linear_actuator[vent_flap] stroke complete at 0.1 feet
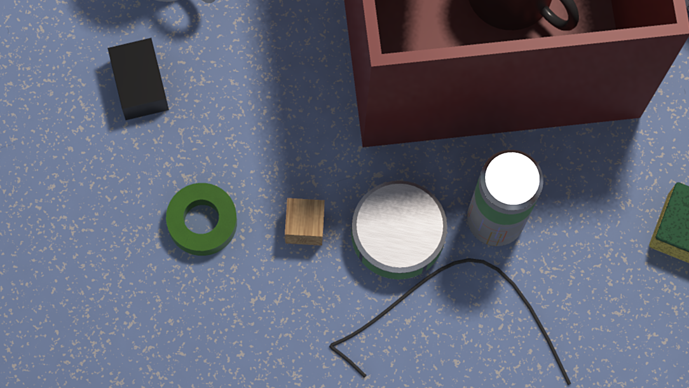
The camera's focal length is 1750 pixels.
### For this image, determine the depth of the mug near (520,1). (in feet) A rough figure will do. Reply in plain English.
Approximately 5 feet.

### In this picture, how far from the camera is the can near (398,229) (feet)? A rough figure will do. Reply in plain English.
I'd say 5 feet.

